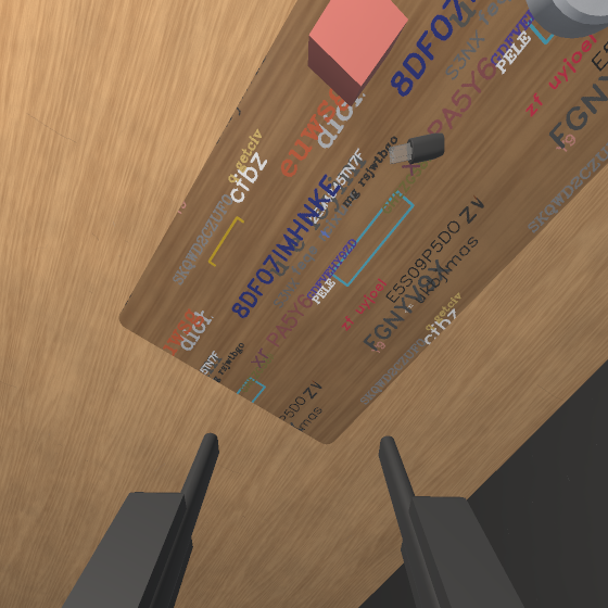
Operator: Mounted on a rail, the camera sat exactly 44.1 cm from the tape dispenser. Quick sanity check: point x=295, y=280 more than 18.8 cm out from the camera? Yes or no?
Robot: yes
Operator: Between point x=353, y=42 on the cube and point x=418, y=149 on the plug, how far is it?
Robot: around 8.2 cm
